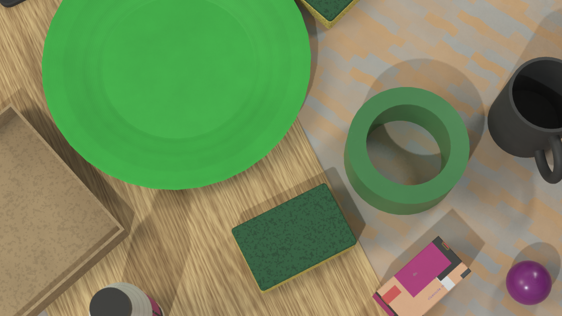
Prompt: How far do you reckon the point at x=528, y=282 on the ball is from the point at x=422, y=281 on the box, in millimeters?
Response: 93 mm

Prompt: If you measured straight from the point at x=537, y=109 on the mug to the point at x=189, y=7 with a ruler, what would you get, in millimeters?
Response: 353 mm

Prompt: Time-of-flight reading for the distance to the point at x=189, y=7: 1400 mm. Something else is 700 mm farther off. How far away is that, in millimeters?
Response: 2100 mm

